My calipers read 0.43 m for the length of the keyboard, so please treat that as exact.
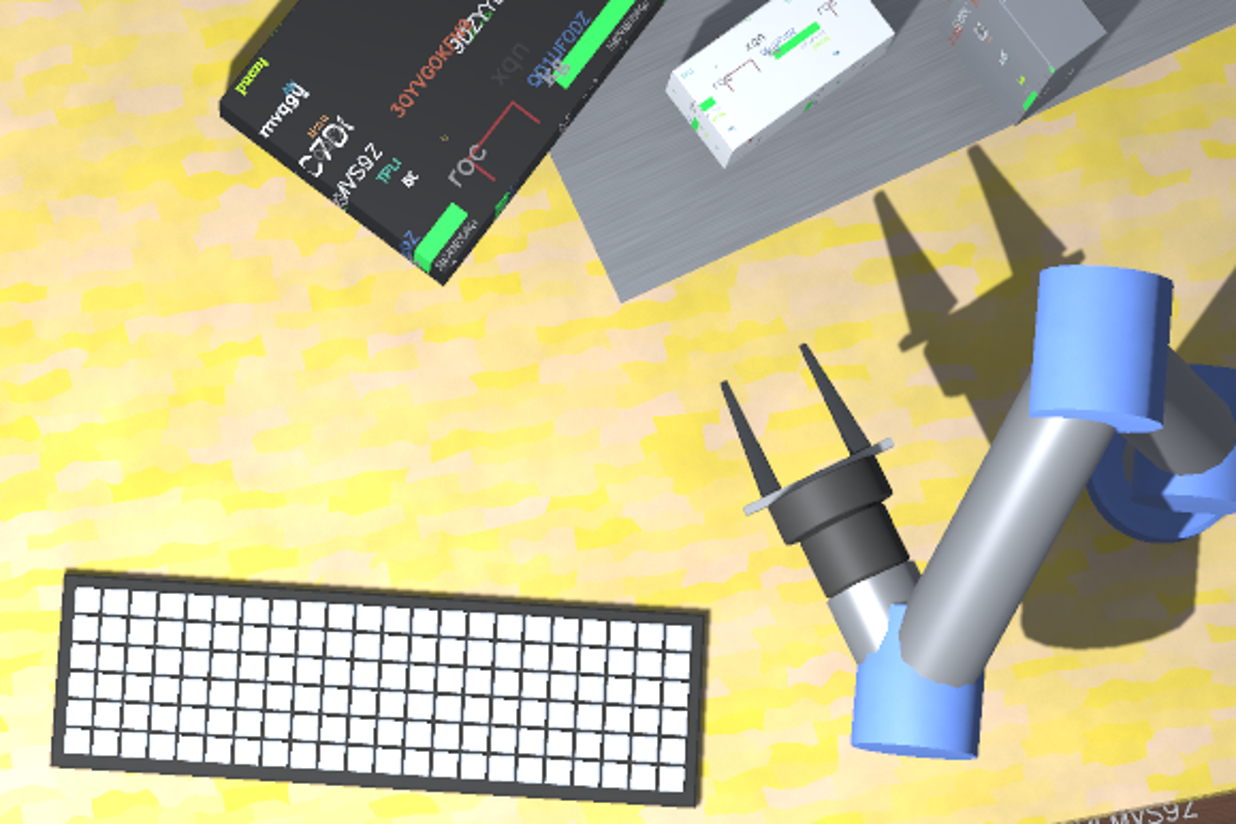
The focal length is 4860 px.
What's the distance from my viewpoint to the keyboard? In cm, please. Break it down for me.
Physical size ~ 43.0 cm, as given
Opposite edges: (57, 670), (699, 711)
Size in pixels = sqrt((699 - 57)**2 + (711 - 670)**2) = 643 px
Depth = focal length * physical size / size in pixels = 4860 * 43.0 / 643 = 325.0 cm
